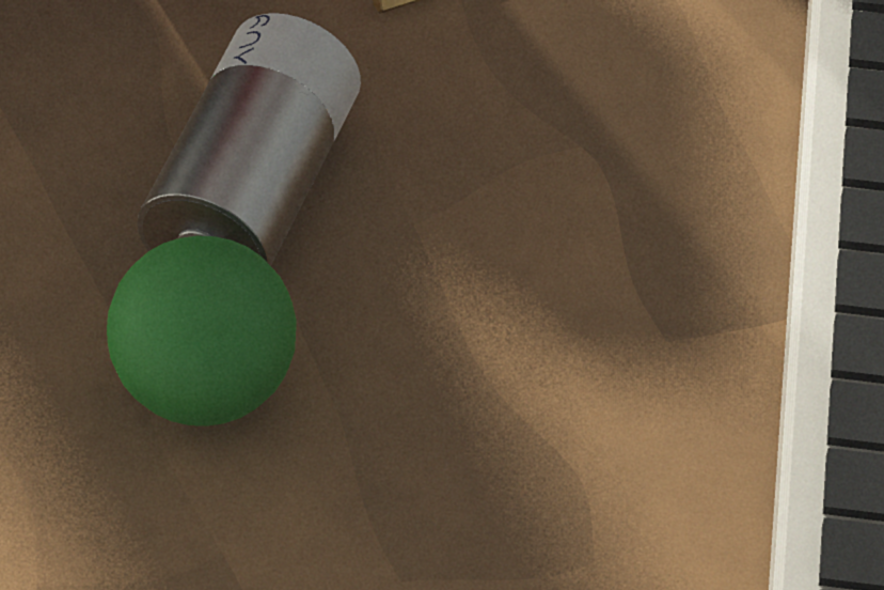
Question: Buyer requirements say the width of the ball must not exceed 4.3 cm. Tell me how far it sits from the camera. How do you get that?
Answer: Real span ≈ 4.2 cm
Endpoints: (107, 331), (295, 331)
Apparent span = 295 - 107 = 188 px
Focal length ≈ 3440 px
Depth = focal length * real span / apparent span = 3440 * 4.2 / 188 = 76.9 cm
